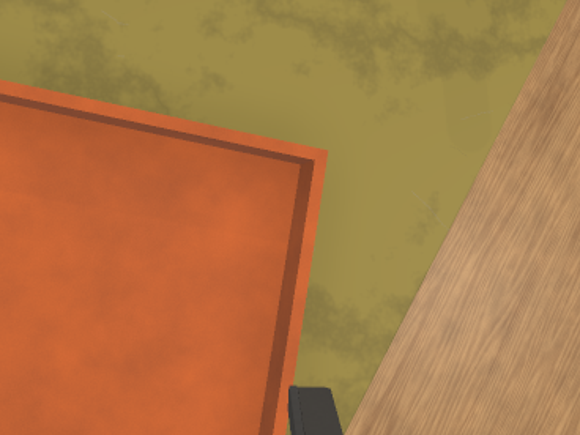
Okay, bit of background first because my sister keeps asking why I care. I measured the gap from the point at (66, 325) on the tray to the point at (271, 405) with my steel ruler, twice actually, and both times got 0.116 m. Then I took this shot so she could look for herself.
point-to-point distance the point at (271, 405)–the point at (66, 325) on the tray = 0.116 m
